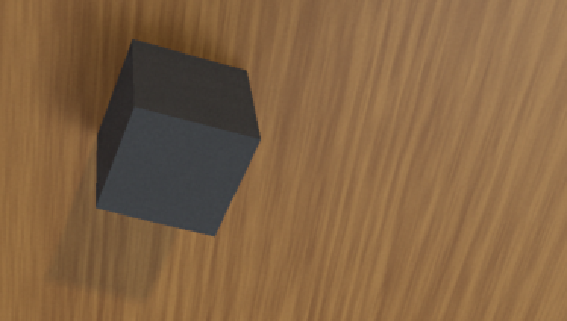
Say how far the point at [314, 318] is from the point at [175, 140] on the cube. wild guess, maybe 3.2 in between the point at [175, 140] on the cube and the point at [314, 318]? 3 in
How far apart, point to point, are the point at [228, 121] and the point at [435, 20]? 1.7 in
